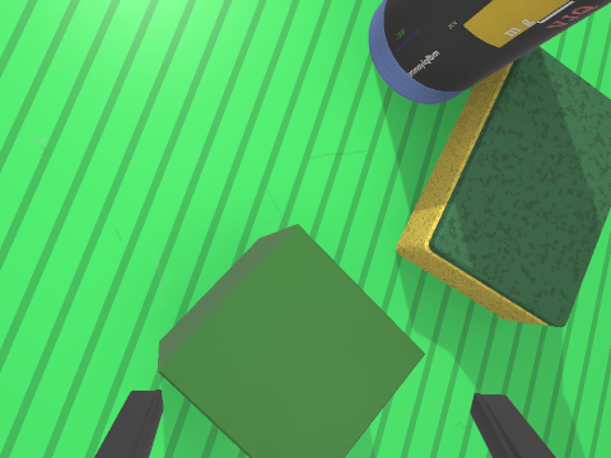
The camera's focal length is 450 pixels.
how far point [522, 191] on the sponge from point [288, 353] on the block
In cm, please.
Around 12.1 centimeters.
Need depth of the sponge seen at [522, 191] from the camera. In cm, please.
The depth is 18.8 centimeters.
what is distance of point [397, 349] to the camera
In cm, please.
Its depth is about 13.7 centimeters.
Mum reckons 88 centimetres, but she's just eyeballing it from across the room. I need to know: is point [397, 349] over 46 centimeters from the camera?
No.
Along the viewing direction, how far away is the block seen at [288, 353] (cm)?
The block seen at [288, 353] sits about 12.7 centimeters away.
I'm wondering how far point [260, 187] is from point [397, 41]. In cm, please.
That's roughly 8.3 centimeters.
